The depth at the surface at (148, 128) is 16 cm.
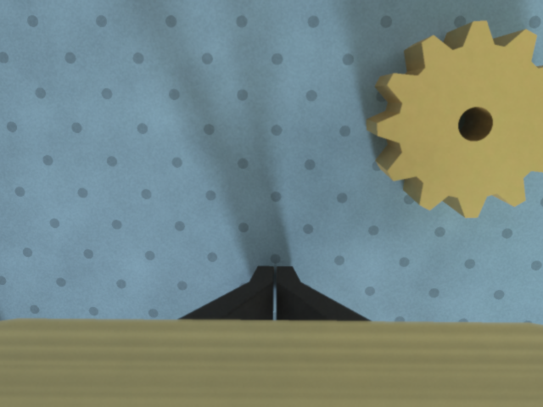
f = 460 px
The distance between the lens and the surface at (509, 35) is 13 cm.
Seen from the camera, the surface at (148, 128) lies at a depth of 16 cm.
